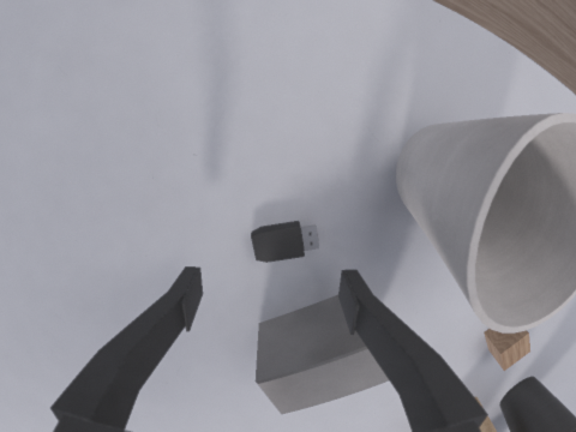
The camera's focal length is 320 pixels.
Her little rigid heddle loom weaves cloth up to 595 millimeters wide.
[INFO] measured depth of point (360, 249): 189 millimeters
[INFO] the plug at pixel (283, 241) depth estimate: 175 millimeters
